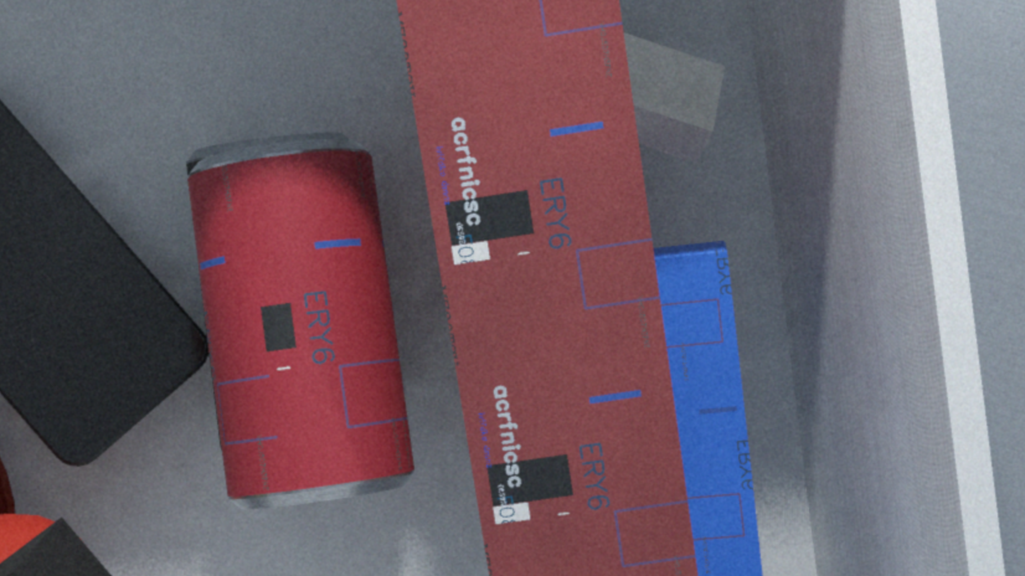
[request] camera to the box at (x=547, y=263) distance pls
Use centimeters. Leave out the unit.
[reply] 55
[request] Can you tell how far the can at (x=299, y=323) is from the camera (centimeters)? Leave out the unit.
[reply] 59.2
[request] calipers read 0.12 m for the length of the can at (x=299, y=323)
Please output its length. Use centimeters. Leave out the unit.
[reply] 12
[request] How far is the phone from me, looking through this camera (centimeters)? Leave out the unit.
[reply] 68.9
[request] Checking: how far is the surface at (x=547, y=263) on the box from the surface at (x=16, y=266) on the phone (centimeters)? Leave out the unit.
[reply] 24.4
